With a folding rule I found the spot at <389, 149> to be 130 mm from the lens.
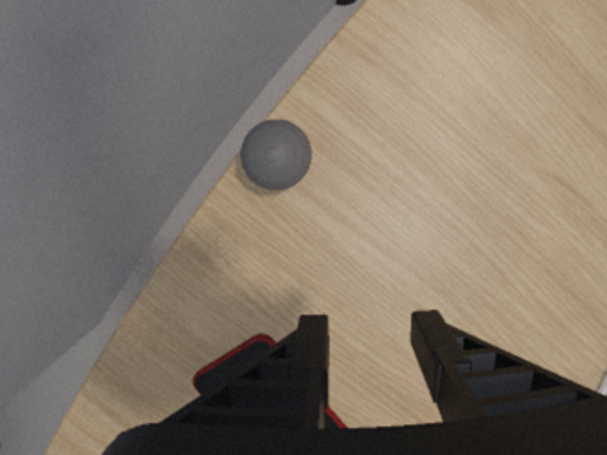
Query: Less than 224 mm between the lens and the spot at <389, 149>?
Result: Yes
